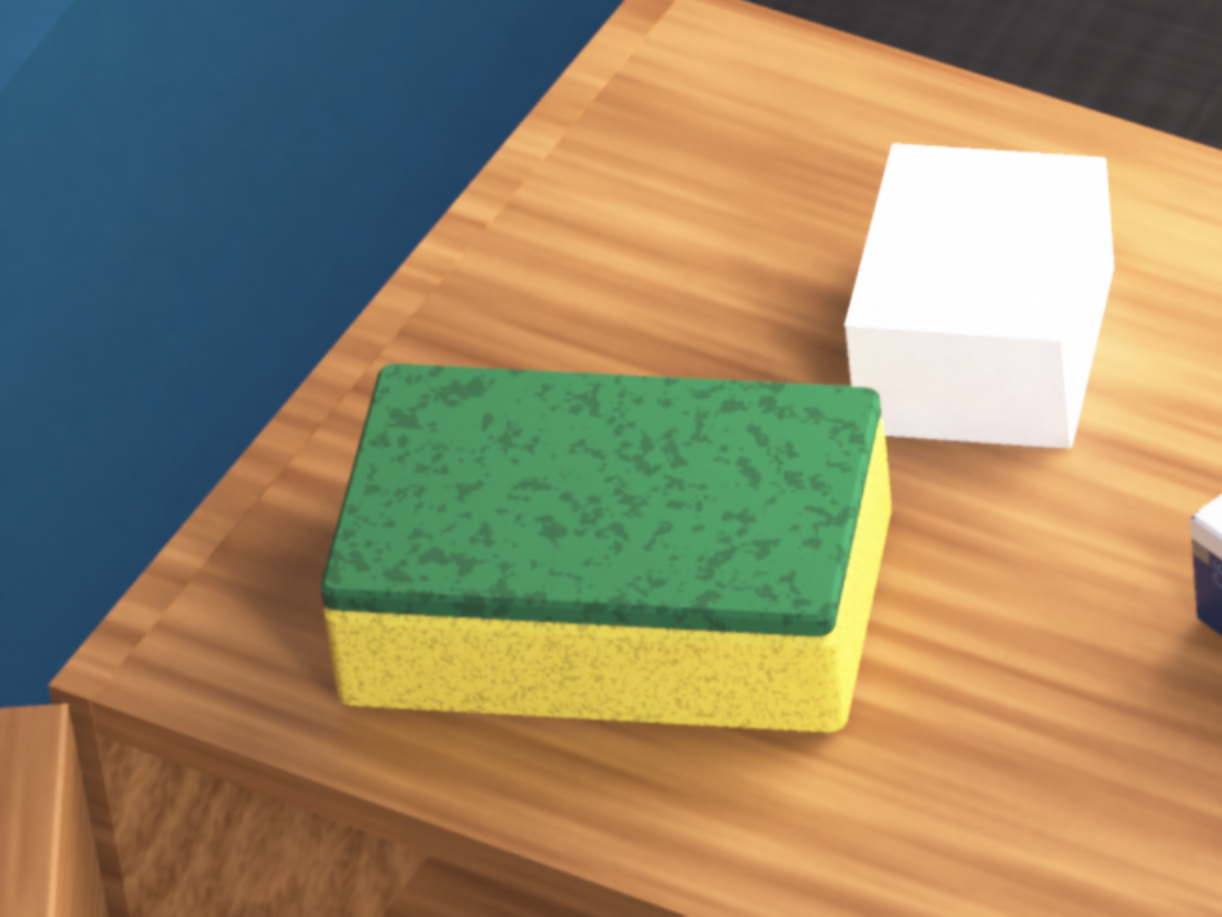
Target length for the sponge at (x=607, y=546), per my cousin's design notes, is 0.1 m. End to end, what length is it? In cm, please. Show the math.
Distance from the camera: about 168.7 cm
Opposite edges: (334, 530), (879, 561)
Span in the image = sqrt((879 - 334)^2 + (561 - 530)^2) = 546 px
Focal length: about 8940 px
Physical span = distance from the camera * span in the image / focal length = 168.7 * 546 / 8940 = 10.3 cm
